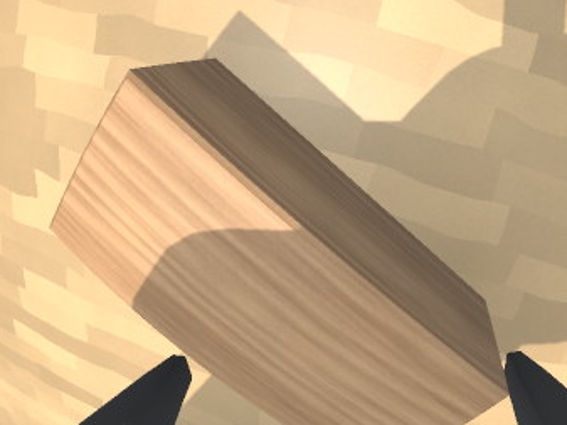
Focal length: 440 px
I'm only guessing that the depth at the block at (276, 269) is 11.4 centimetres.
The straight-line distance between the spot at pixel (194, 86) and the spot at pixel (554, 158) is 8.5 centimetres.
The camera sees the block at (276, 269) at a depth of 7.7 centimetres.
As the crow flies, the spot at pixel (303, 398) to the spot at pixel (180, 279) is 3.5 centimetres.
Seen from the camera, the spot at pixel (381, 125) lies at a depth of 10.2 centimetres.
